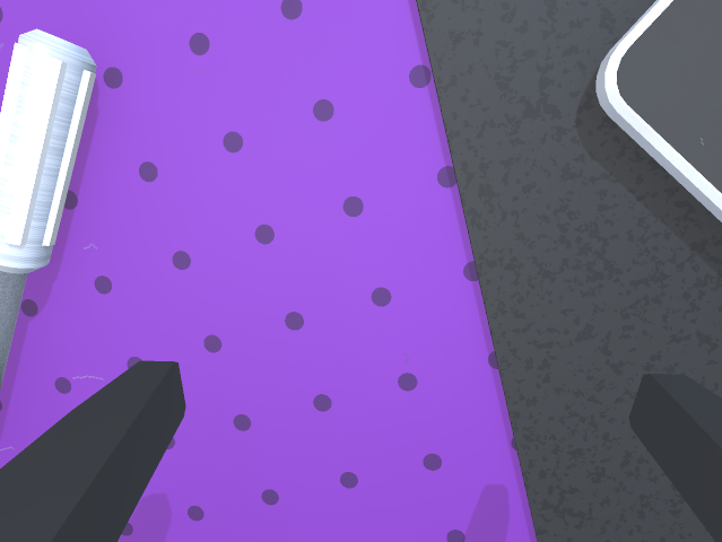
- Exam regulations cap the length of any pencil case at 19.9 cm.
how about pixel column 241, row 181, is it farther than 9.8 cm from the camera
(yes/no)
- Yes
